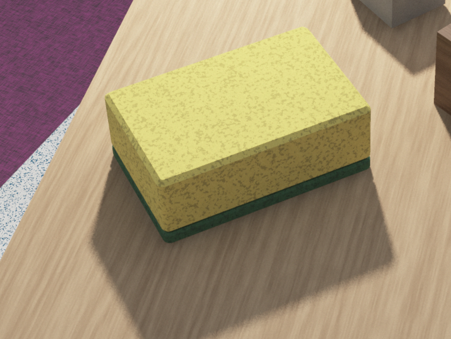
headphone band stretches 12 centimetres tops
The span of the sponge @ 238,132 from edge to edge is 6.9 centimetres.
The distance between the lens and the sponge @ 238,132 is 60.9 centimetres.
